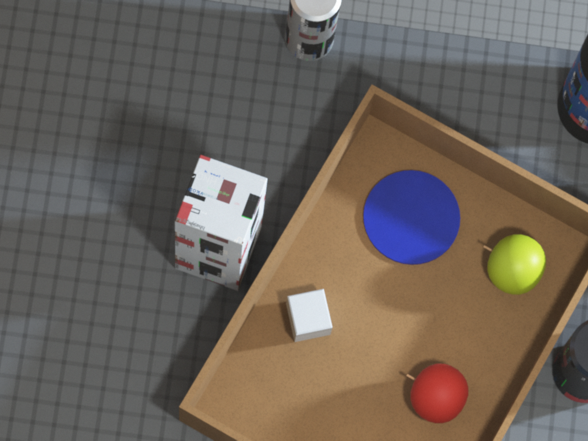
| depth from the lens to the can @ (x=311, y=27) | 2.5 metres. |
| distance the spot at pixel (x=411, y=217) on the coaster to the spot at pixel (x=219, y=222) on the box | 0.3 metres. |
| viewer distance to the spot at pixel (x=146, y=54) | 2.6 metres. |
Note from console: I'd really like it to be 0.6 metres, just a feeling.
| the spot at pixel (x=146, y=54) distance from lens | 2.6 metres. |
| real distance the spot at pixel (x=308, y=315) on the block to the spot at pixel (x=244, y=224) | 0.2 metres. |
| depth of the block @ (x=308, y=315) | 2.5 metres. |
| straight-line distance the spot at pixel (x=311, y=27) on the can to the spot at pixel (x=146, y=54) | 0.2 metres. |
